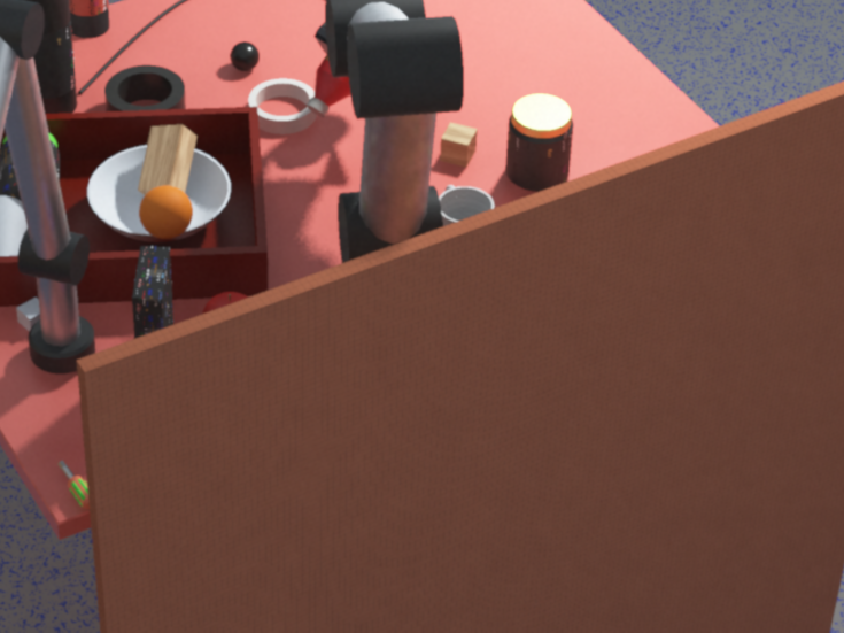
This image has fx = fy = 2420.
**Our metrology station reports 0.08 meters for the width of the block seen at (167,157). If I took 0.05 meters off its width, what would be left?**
Going by the figure you gave, it's 0.03 meters.

